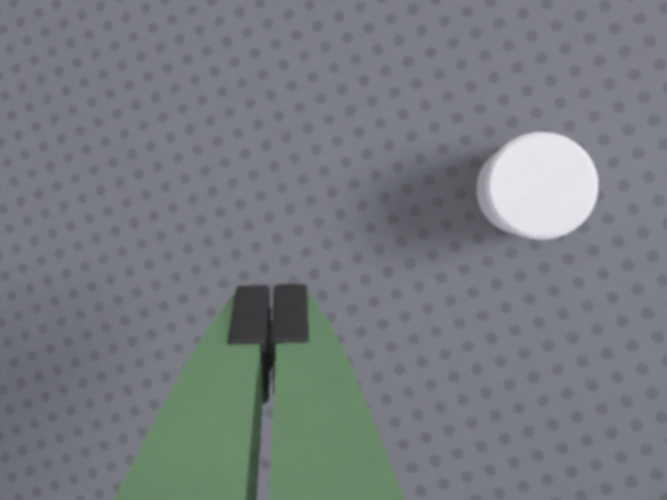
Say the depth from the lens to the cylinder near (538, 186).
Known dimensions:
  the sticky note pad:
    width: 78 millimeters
190 millimeters or so.

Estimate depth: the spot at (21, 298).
Its depth is about 252 millimeters.

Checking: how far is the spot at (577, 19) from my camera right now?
Looks like 218 millimeters.

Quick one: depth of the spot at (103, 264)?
It's about 246 millimeters away.

